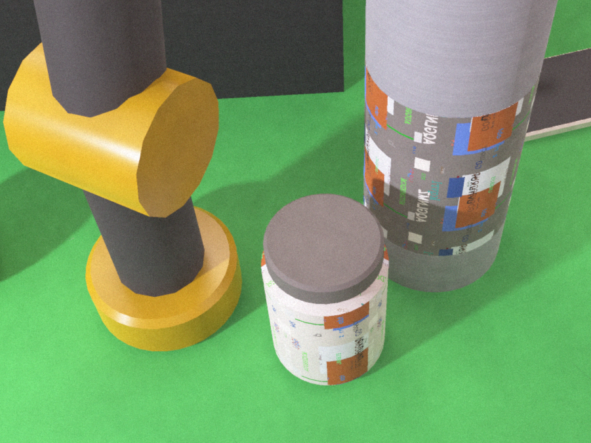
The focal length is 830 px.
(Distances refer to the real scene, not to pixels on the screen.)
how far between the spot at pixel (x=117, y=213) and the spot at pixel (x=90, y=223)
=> 150 mm
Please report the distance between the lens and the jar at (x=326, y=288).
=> 398 mm
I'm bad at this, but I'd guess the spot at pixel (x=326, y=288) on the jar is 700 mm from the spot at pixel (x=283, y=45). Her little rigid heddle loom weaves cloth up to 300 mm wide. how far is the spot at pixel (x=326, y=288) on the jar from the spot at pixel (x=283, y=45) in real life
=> 246 mm
